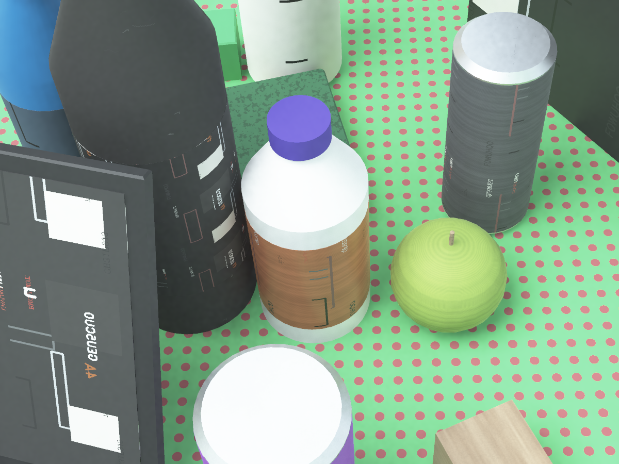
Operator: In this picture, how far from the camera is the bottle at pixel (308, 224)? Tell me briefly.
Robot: Looks like 492 mm.
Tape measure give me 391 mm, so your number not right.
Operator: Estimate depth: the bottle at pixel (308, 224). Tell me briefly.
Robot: Based on your figure, 391 mm.
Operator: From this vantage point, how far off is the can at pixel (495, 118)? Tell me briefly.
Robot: 422 mm.
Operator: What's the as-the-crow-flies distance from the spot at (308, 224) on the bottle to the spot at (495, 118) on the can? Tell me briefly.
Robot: It comes to 94 mm.
